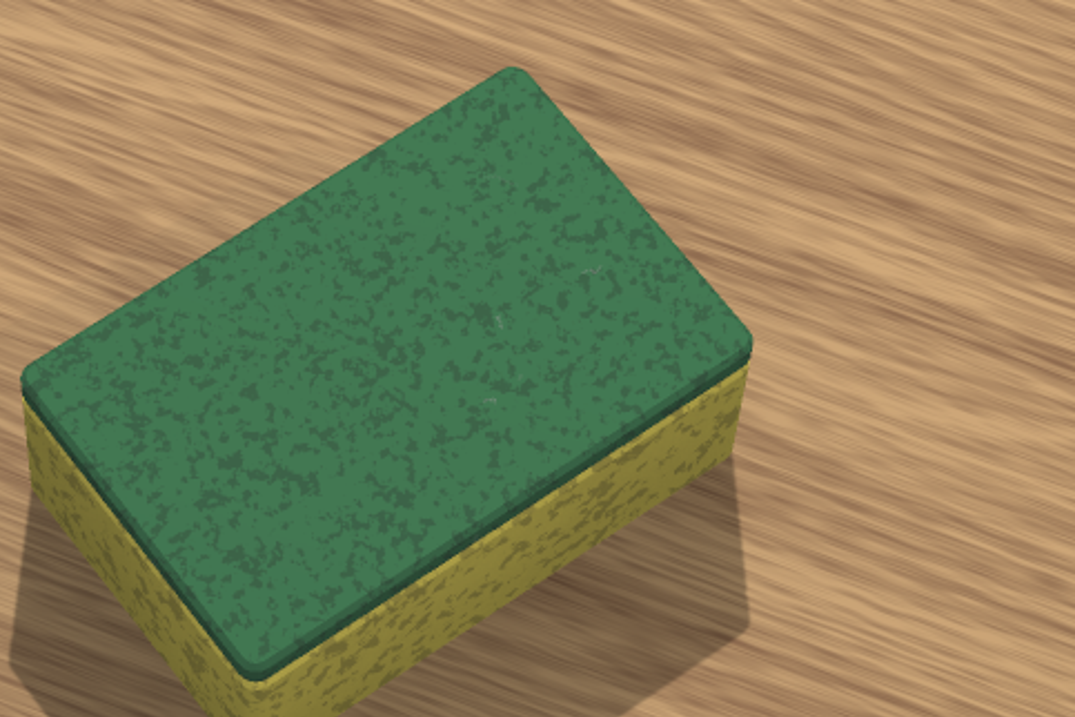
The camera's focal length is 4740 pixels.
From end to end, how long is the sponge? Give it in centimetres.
10.8 cm
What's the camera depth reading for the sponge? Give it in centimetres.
76.1 cm
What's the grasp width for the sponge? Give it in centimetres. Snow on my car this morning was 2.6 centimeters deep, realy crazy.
7.5 cm
